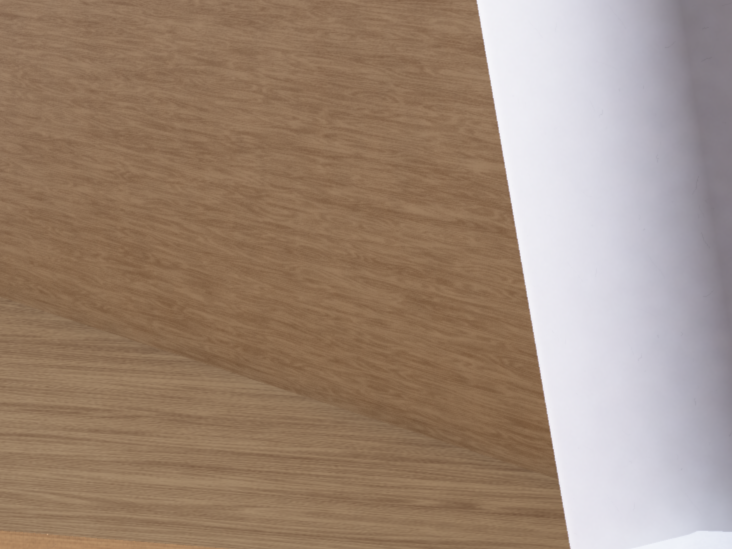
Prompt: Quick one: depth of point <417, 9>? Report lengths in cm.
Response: ~368.9 centimeters

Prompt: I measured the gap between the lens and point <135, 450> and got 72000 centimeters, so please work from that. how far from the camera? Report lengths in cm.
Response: About 381.4 centimeters, going by the photo. Is 72000 centimeters a typo?

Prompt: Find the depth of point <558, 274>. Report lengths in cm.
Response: ~47.1 centimeters

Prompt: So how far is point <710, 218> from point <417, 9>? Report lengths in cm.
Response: ~327.5 centimeters

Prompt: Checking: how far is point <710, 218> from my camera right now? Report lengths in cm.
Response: ~45 centimeters

